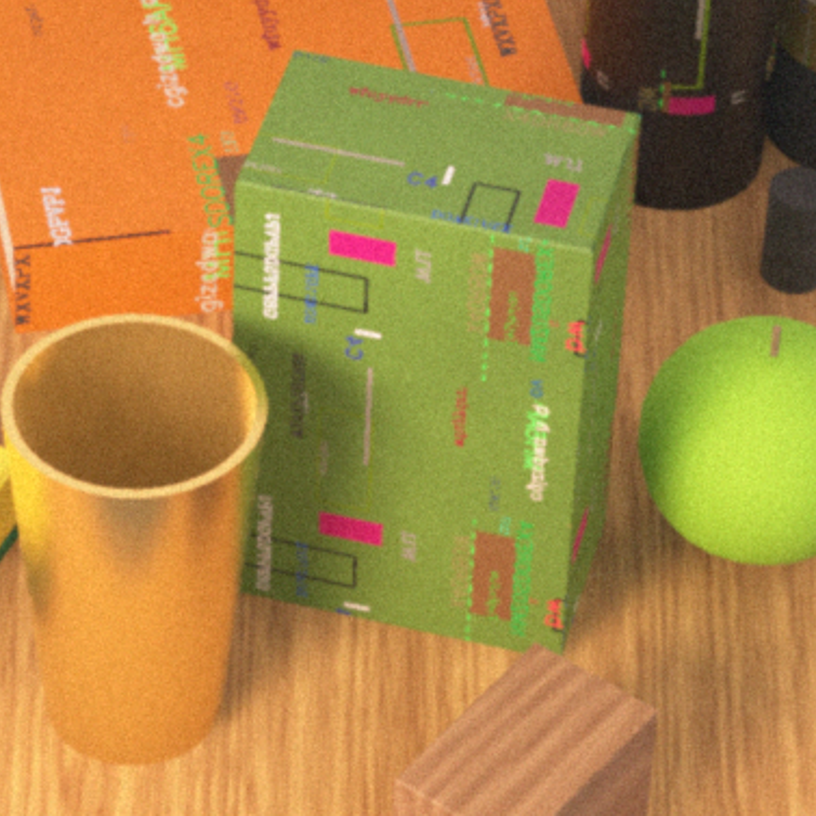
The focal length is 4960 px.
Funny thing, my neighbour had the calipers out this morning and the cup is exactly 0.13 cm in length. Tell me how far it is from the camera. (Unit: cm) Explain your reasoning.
0.13 cm can't be right, so I'll go by the picture.
True size ≈ 12.6 cm
Edge pixels: (120, 314), (185, 751)
Apparent size = √((185 - 120)² + (751 - 314)²) = 442 px
Depth = focal length · true size / apparent size = 4960 · 12.6 / 442 = 141.4 cm
